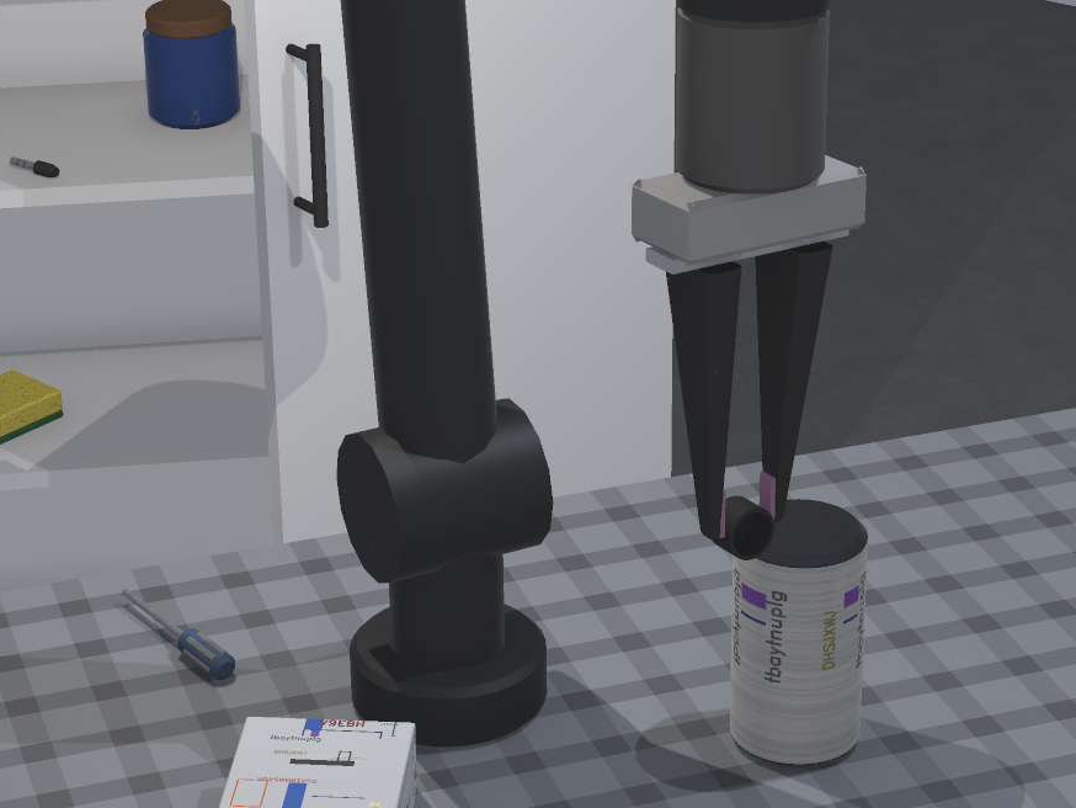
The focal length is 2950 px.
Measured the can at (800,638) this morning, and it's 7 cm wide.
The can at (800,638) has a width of 7 cm.
